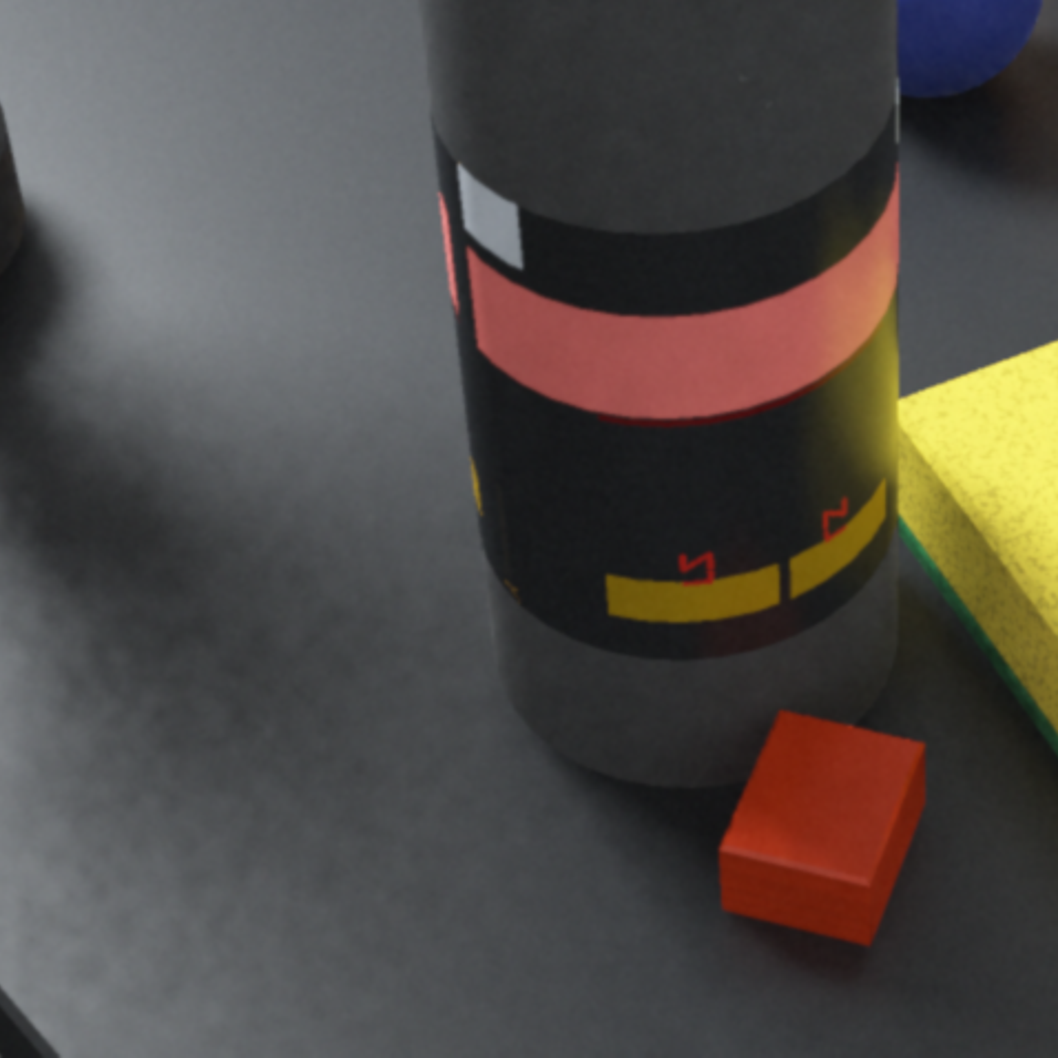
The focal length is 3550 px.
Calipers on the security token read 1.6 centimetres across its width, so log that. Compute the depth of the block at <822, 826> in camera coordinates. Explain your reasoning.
Physical span ≈ 3.5 cm
Endpoints: (737, 805), (905, 846)
Span in pixels = √((905 − 737)² + (846 − 805)²) = 173 px
Distance = focal length × physical span / span in pixels = 3550 × 3.5 / 173 = 71.8 cm
